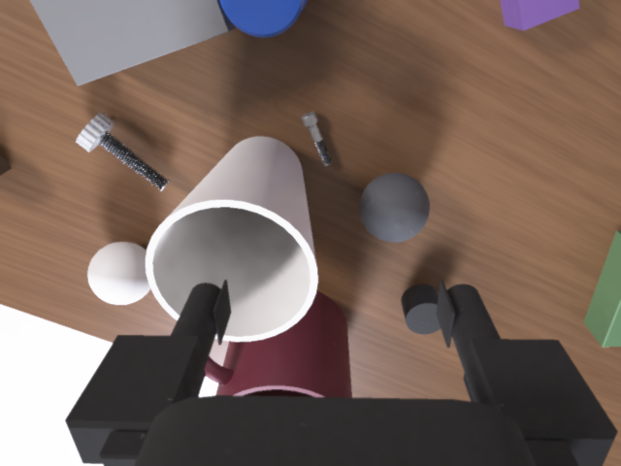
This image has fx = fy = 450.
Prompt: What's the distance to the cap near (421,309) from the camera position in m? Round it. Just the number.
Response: 0.31

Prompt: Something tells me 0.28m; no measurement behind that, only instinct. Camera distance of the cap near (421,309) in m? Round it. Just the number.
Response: 0.31

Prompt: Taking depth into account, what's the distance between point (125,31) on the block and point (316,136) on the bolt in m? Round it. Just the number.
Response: 0.11

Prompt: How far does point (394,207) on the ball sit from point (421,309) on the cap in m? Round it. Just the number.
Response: 0.09

